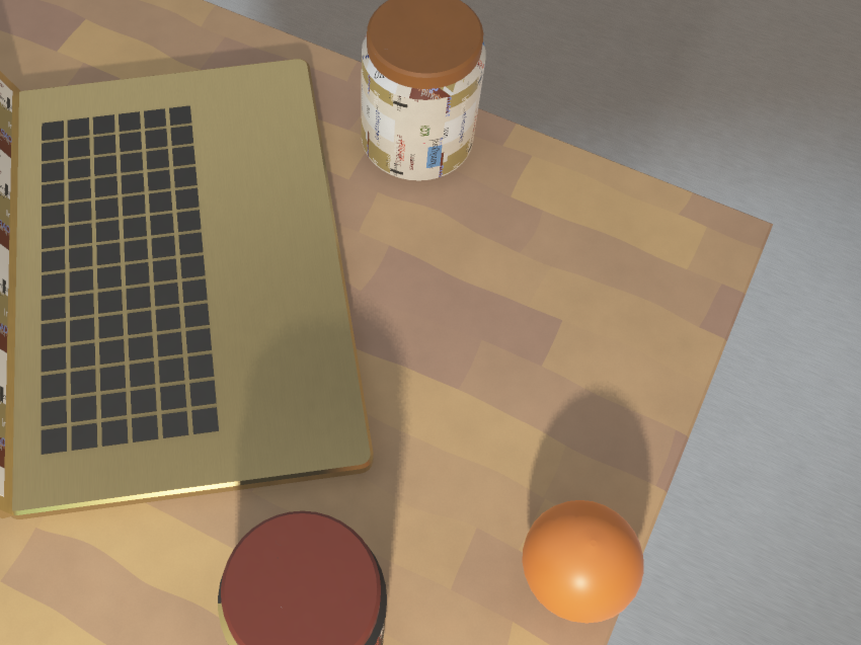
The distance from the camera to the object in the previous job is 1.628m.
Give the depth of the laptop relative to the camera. 0.755m
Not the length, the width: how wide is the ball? 0.064m
